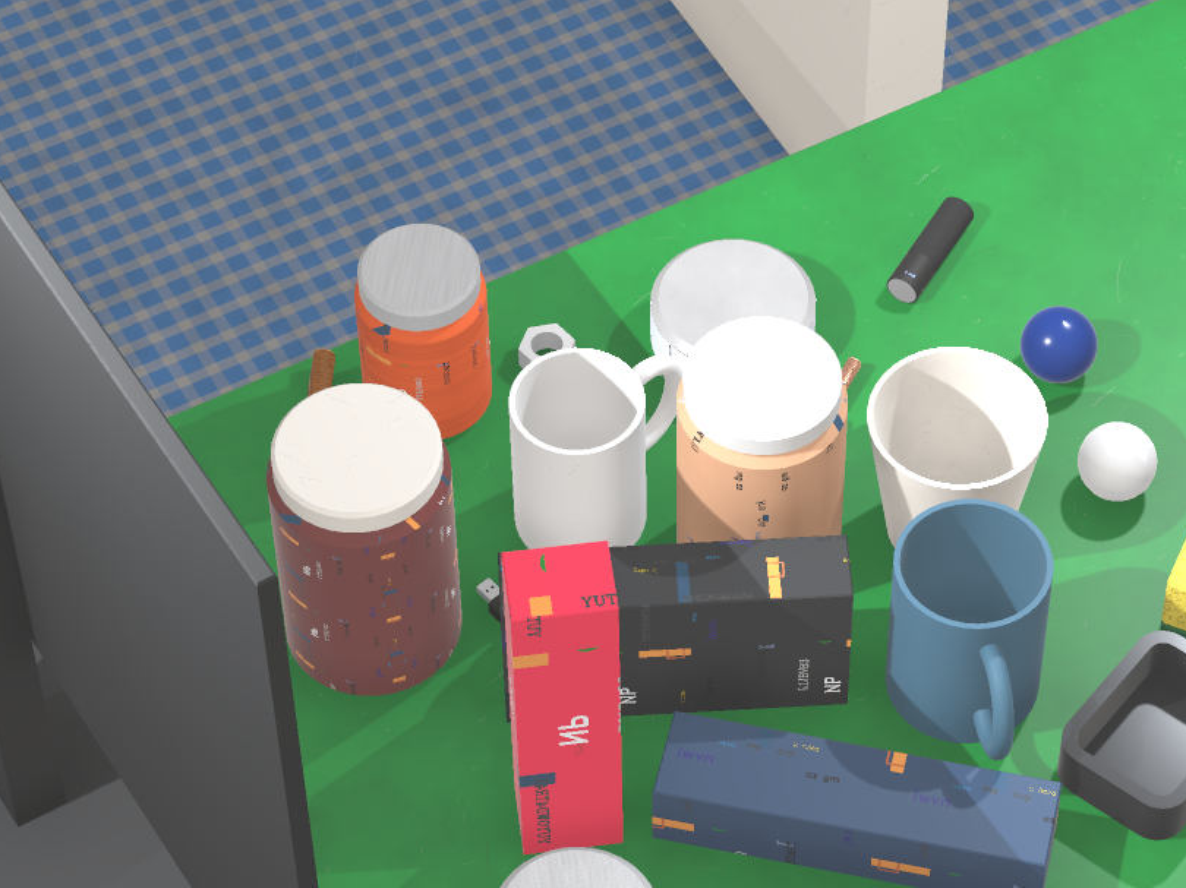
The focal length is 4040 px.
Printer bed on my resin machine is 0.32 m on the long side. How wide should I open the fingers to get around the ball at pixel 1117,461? 0.04 m
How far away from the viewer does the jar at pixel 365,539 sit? 1.85 m
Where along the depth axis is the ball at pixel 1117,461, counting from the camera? 2.01 m
